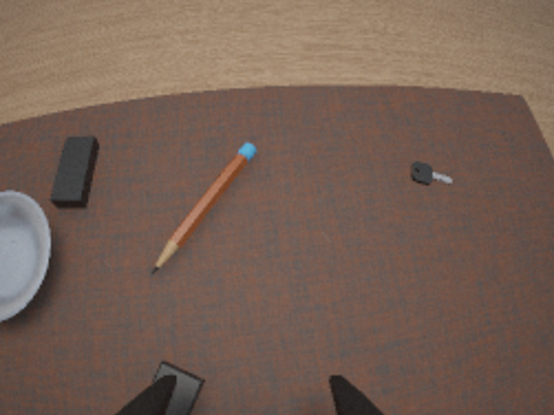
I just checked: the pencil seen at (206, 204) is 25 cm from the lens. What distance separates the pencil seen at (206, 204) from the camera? 25 cm
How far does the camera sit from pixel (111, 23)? 121.2 cm
